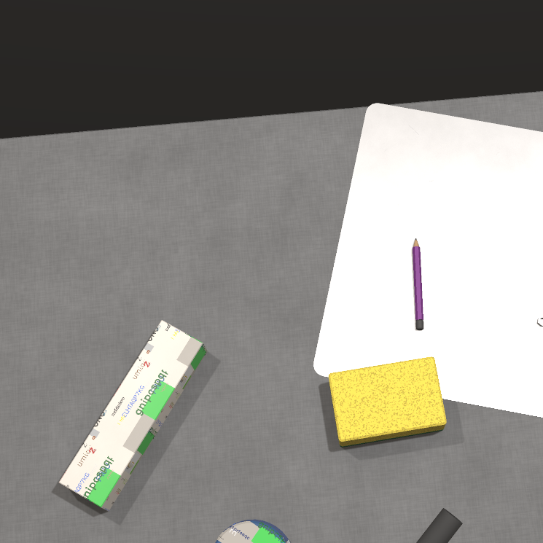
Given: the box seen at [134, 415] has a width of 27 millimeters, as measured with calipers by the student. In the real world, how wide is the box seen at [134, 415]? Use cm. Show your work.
True span ≈ 2.7 cm (your figure)
So the width is 2.7 cm.
